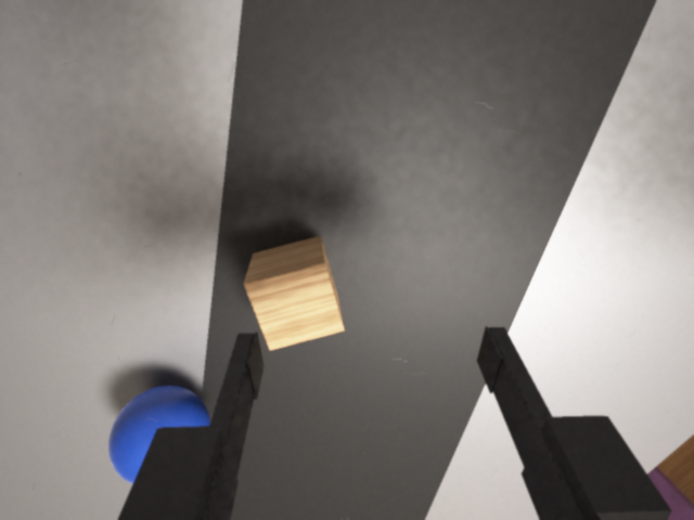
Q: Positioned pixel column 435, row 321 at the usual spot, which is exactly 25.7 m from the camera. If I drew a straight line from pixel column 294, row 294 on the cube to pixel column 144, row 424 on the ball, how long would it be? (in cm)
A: Roughly 11.6cm
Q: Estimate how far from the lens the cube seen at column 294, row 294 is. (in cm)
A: Roughly 19.1cm
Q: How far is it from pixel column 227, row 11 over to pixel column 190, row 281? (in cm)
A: Roughly 14.4cm
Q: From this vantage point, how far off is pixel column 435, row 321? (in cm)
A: It looks closer to 25.7cm, so I'd double-check that 25.7 m.
